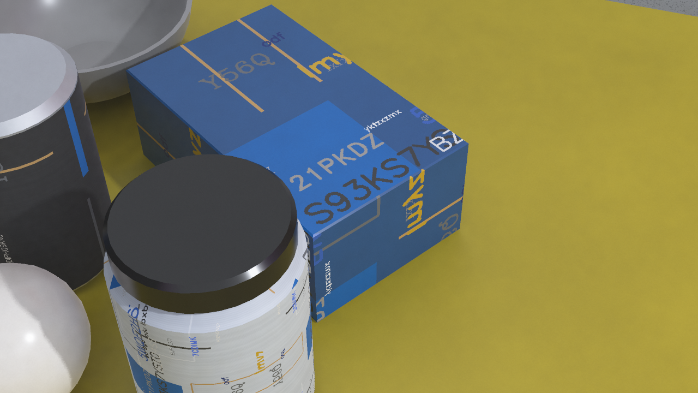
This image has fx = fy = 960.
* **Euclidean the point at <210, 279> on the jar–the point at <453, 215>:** 189 mm
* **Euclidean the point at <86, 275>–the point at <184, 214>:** 138 mm
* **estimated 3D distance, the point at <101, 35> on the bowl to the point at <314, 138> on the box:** 227 mm
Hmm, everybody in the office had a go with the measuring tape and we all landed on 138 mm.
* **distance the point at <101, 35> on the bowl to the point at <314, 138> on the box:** 138 mm
